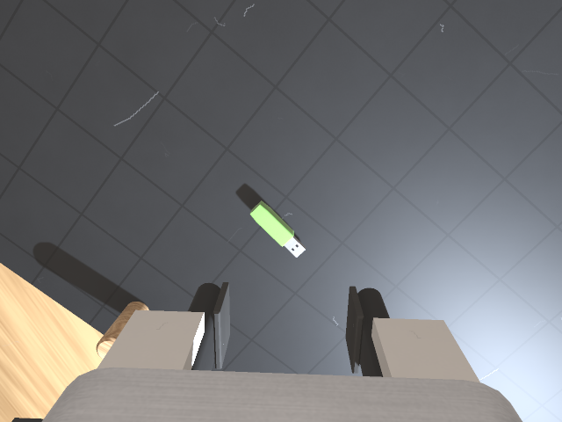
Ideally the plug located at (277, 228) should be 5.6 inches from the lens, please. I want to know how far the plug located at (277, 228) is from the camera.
10.4 inches.
